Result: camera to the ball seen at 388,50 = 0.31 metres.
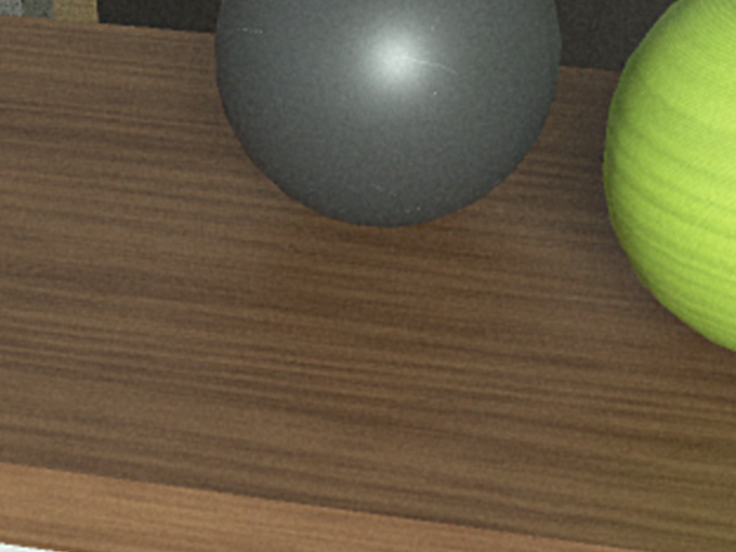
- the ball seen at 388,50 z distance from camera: 0.31 metres.
